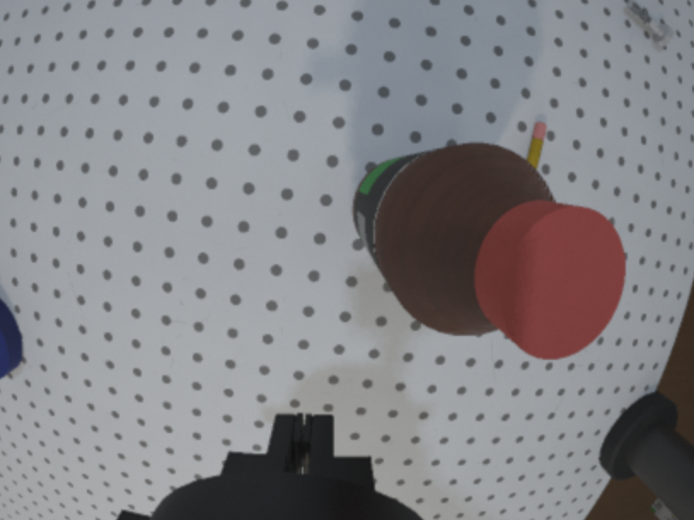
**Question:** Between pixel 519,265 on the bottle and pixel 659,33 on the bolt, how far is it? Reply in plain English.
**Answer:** ~287 mm

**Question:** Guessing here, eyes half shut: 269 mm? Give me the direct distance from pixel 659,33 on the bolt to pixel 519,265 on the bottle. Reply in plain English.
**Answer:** ~287 mm

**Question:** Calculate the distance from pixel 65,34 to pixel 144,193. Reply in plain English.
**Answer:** roughly 127 mm

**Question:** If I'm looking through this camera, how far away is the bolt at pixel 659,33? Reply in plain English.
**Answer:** About 183 mm from the camera.

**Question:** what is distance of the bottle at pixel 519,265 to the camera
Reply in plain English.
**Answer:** It's about 62 mm away.

